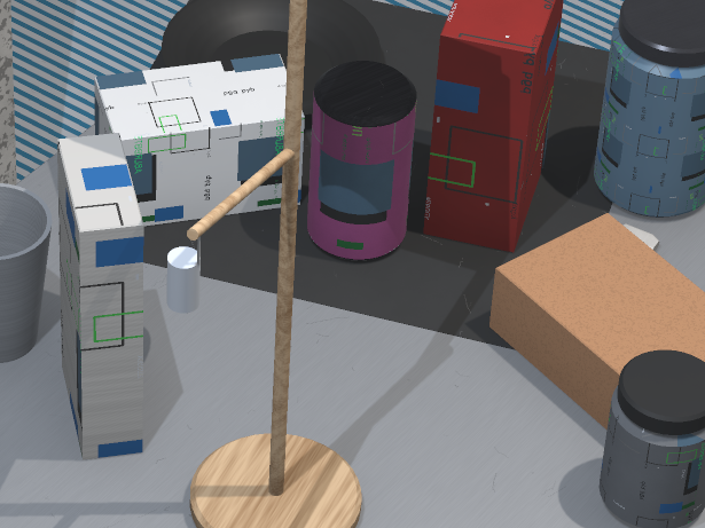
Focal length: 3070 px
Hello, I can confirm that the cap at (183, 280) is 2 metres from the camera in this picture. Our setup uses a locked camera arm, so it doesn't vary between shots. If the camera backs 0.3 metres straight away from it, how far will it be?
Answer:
Going by the figure you gave, it's 2.3 metres.
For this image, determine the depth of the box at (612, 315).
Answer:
The box at (612, 315) sits 2.43 metres from the camera.
